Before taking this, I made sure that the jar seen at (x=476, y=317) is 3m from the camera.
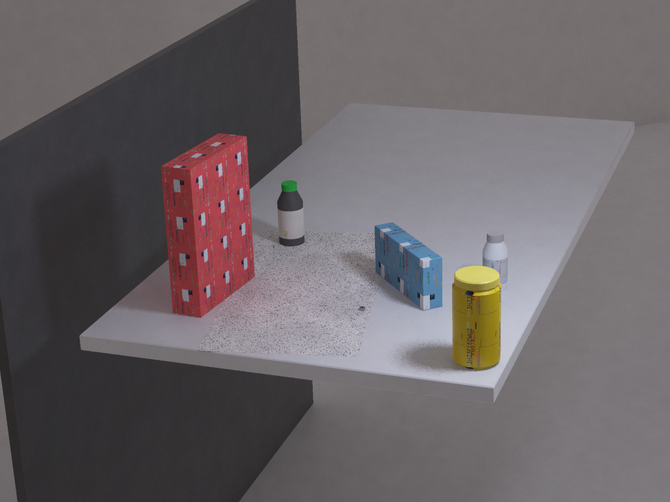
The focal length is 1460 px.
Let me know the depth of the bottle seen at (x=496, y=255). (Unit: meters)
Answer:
3.38m
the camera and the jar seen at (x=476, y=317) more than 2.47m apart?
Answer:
yes
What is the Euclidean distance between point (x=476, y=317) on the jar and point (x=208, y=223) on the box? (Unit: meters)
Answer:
0.68m
